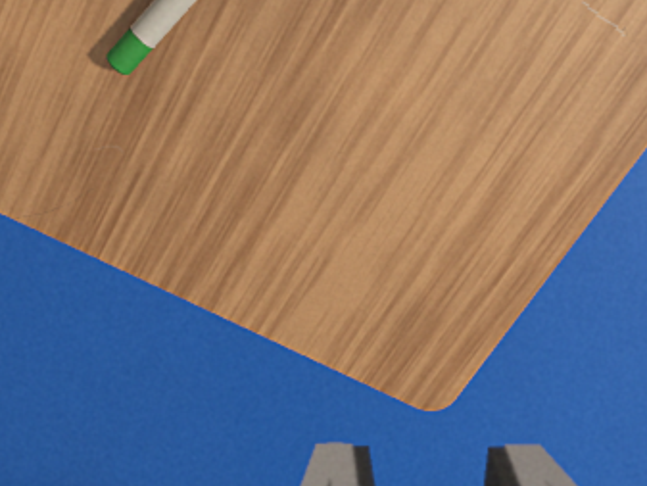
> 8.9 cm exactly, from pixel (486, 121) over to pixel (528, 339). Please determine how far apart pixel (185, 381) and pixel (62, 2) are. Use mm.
151 millimeters
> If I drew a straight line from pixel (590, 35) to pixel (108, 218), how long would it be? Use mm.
174 millimeters
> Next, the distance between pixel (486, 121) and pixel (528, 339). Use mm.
89 millimeters
